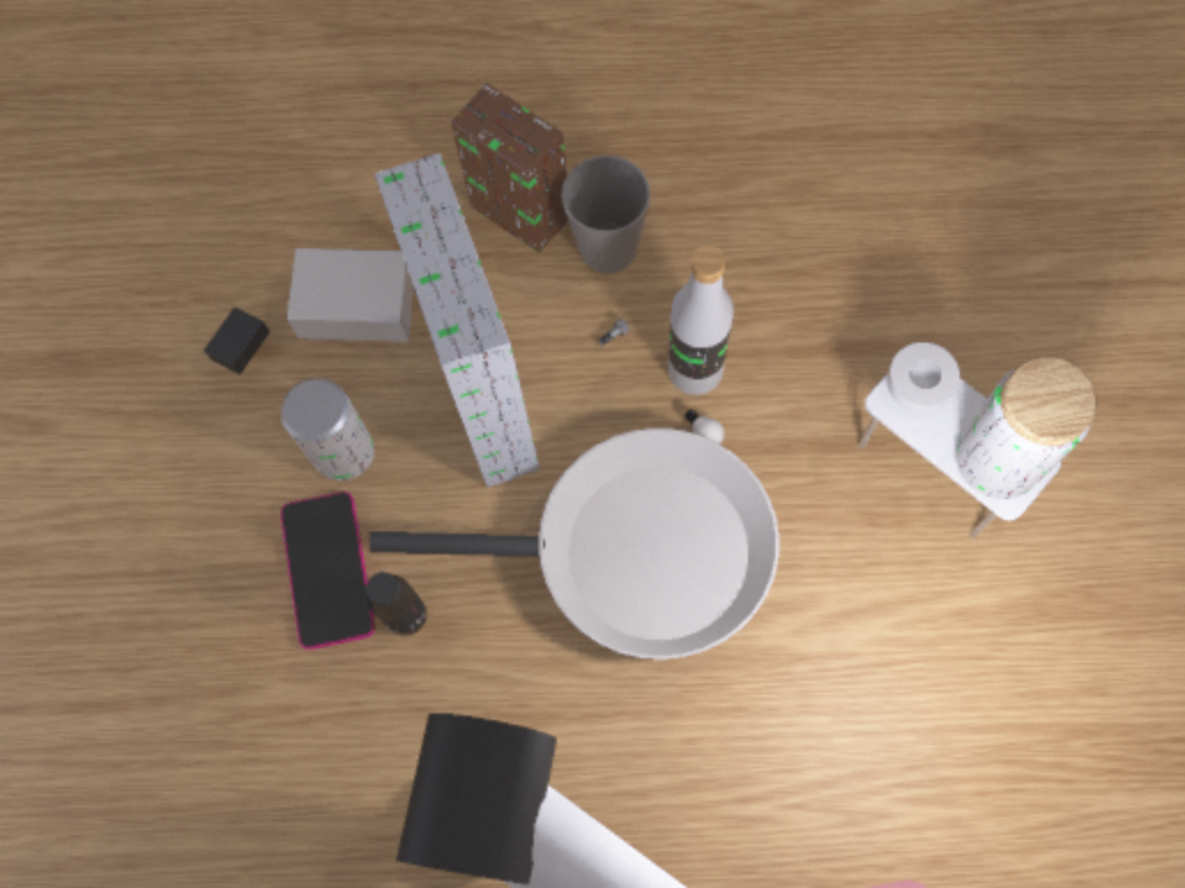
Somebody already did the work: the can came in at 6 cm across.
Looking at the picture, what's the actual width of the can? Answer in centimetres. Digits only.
6

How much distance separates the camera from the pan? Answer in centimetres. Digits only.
116.8

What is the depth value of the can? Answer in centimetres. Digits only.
107.9

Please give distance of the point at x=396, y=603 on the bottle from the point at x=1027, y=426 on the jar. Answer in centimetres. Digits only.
56.9

